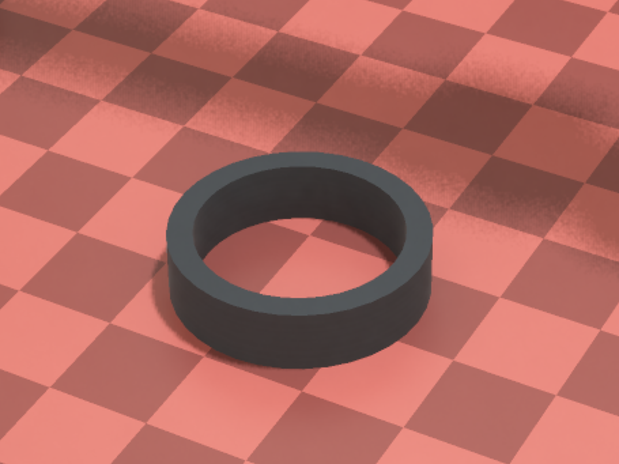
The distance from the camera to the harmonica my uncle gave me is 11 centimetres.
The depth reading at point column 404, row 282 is 79.7 centimetres.
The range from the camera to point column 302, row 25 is 97 centimetres.
